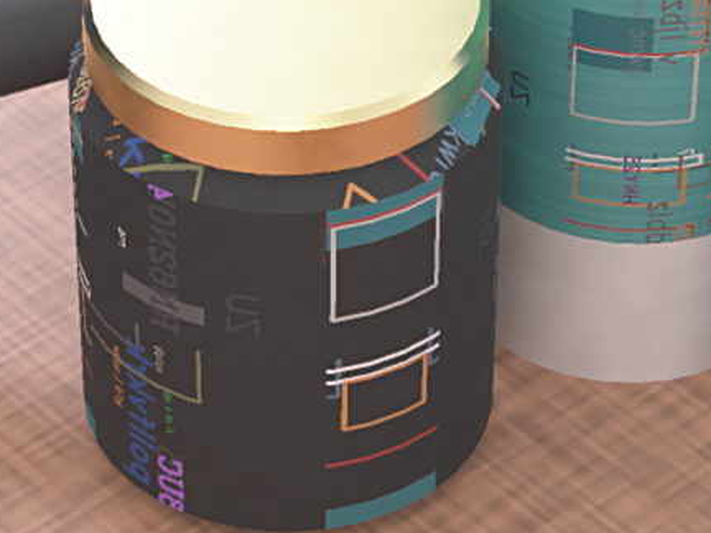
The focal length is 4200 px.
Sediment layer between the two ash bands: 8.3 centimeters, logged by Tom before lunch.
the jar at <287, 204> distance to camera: 82.1 centimeters
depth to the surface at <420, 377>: 86.3 centimeters
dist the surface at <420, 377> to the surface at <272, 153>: 7.1 centimeters
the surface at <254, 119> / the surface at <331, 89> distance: 1.7 centimeters
